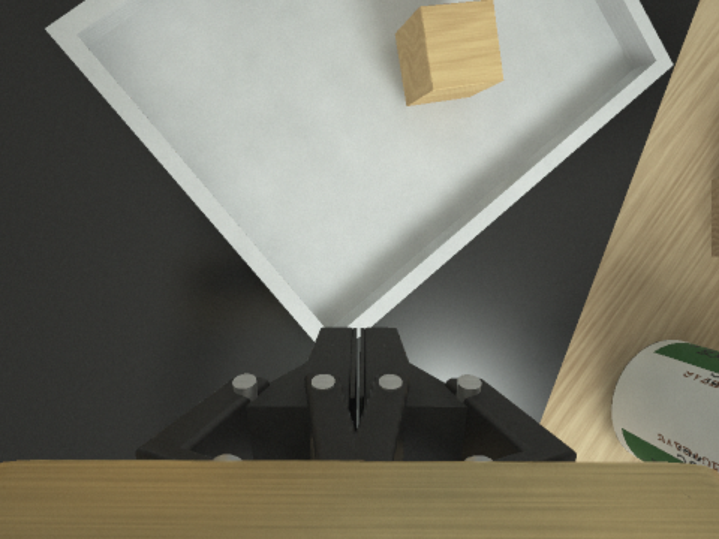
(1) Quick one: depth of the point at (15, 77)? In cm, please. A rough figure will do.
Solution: It's about 20 cm away.
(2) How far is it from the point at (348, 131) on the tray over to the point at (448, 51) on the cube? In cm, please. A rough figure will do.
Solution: They're about 6 cm apart.
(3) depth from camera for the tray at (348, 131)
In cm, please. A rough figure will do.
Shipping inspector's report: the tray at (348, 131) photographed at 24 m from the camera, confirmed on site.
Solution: Roughly 24 cm. The 24 m figure must have the wrong number or unit.
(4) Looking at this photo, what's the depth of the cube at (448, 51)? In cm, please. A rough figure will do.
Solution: 21 cm or so.
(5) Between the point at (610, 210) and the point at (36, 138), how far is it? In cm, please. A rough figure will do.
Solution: Somewhere around 28 cm.
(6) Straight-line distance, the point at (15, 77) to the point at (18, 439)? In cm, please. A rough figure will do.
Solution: The distance is about 15 cm.
